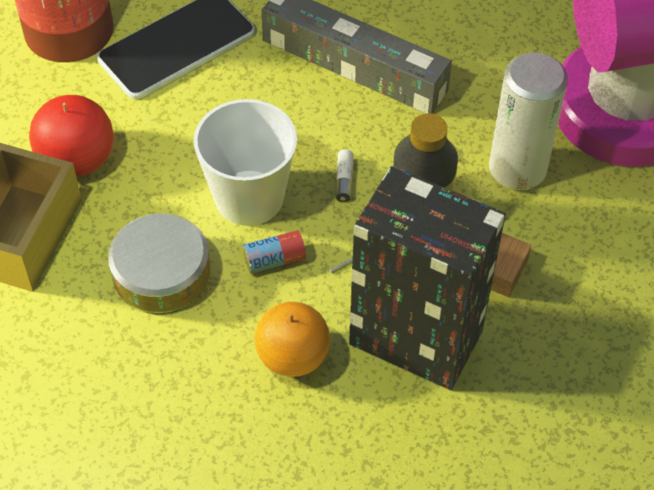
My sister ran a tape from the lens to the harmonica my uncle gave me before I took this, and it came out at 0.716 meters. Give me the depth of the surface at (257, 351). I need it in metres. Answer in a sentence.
It's 1.126 meters away.
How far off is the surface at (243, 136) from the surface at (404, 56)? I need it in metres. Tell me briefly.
0.175 meters
